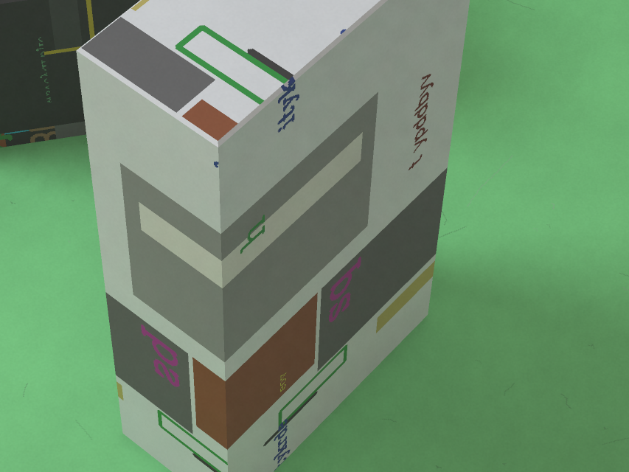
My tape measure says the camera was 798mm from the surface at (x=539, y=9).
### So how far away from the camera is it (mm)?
The surface at (x=539, y=9) is at a depth of 798mm.

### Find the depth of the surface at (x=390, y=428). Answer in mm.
The distance between the lens and the surface at (x=390, y=428) is 667mm.

